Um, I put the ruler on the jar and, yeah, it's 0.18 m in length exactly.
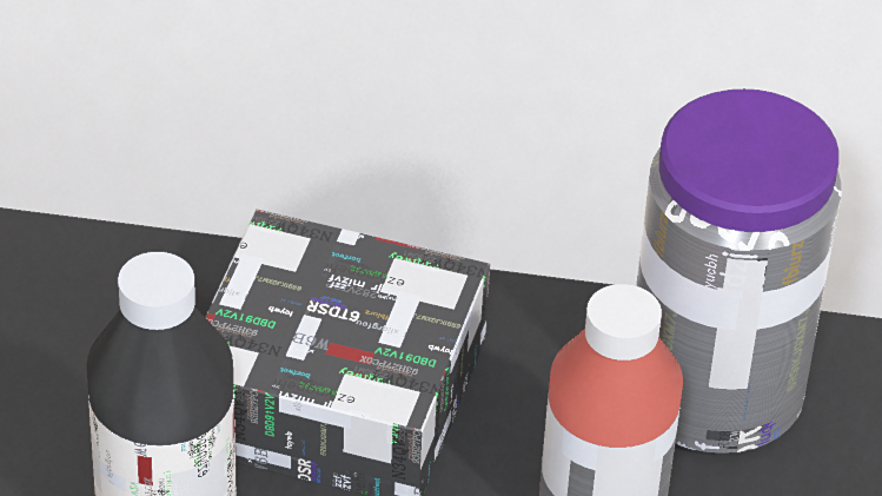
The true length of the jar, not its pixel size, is 0.18 m.
